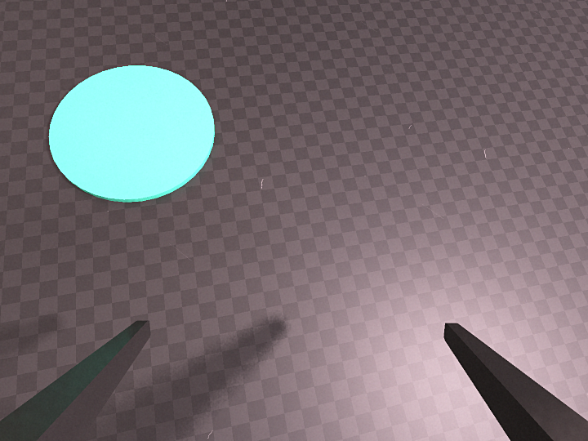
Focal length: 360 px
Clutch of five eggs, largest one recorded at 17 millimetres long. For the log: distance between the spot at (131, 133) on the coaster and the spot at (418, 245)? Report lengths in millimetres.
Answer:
189 millimetres
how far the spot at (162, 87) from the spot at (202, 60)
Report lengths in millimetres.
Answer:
37 millimetres
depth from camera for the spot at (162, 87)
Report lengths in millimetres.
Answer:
234 millimetres
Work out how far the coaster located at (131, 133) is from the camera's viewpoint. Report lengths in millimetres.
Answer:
220 millimetres
